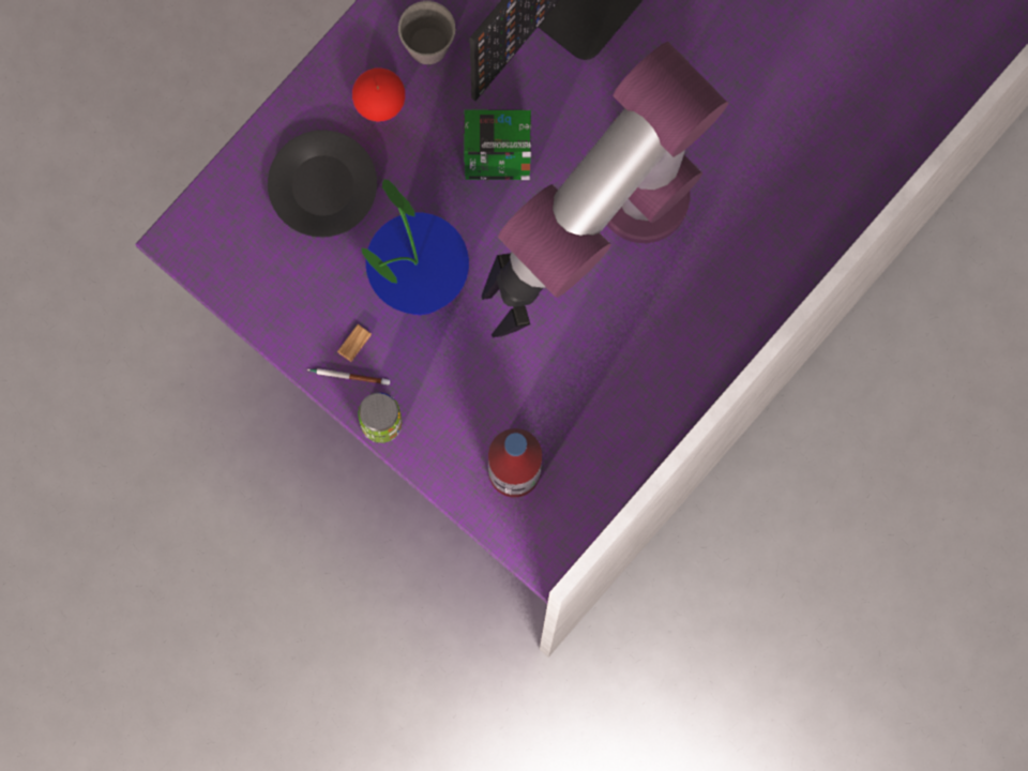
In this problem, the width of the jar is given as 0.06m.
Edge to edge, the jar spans 0.06m.
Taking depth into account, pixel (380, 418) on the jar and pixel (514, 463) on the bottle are 0.25m apart.
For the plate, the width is 0.17m.
